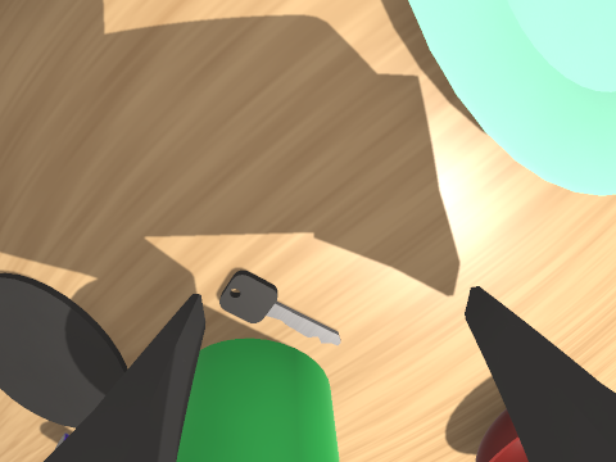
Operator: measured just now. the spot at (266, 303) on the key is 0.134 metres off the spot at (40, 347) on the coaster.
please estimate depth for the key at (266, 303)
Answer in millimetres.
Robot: ~169 mm
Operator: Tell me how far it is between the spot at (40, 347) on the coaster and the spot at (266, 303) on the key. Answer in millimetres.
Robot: 134 mm
